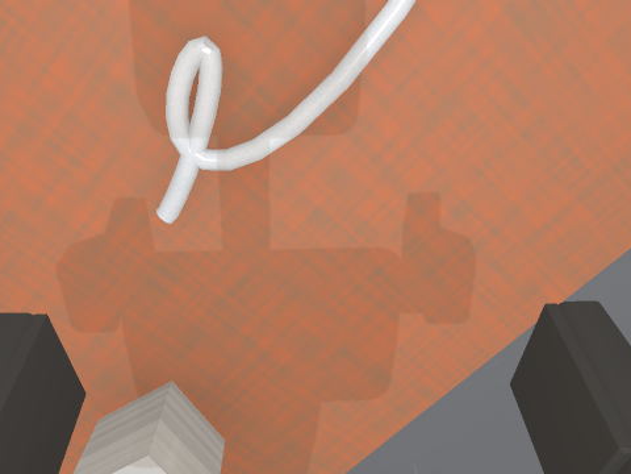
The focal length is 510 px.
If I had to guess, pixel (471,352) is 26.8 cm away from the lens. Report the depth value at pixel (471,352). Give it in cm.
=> around 19.9 cm
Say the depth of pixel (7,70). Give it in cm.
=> around 15 cm
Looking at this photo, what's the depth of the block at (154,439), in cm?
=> around 17.1 cm
